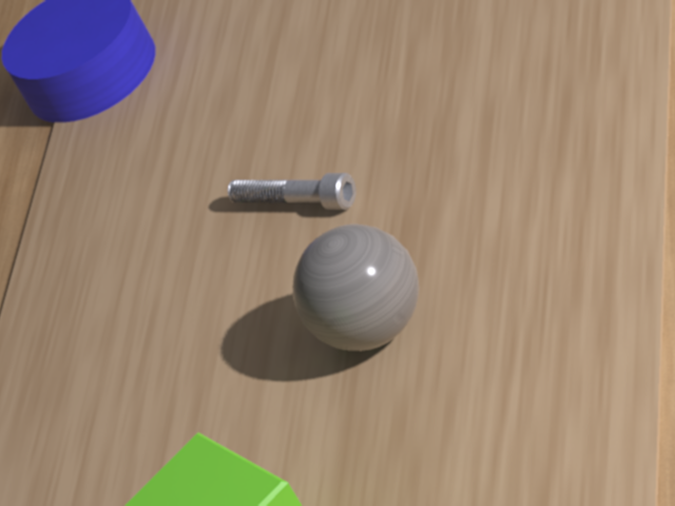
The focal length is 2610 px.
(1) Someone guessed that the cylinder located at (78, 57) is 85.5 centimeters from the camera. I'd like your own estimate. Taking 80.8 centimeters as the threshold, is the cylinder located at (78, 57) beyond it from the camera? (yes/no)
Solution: Yes
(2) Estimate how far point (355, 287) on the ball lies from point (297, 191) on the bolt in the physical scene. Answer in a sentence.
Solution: The direct distance between point (297, 191) on the bolt and point (355, 287) on the ball works out to 9.2 centimeters.
